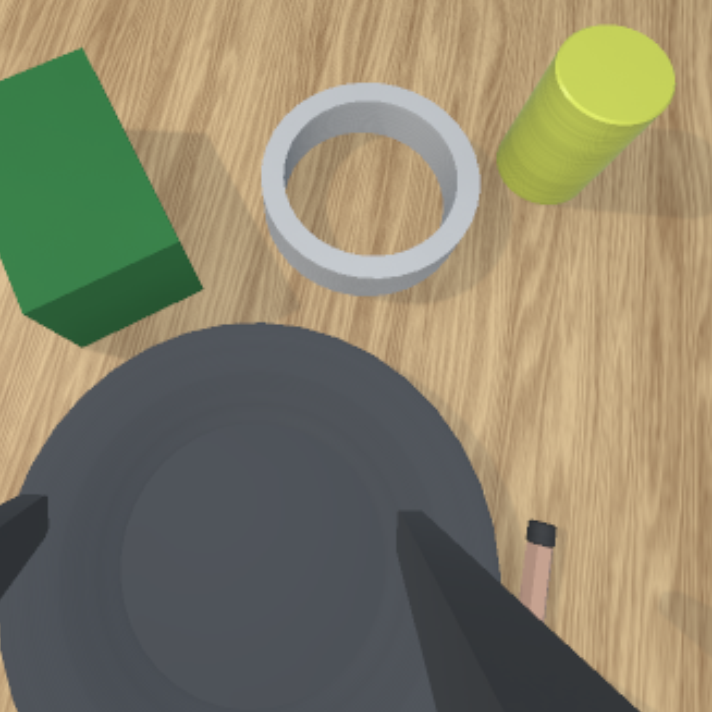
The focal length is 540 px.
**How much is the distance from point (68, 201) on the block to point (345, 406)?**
~0.132 m.

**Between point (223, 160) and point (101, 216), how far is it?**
~0.086 m.

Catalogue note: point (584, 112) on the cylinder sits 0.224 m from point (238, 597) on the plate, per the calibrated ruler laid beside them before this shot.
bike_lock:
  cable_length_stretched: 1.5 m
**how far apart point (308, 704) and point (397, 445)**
~0.099 m.

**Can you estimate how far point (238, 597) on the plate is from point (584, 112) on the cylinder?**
0.224 m.

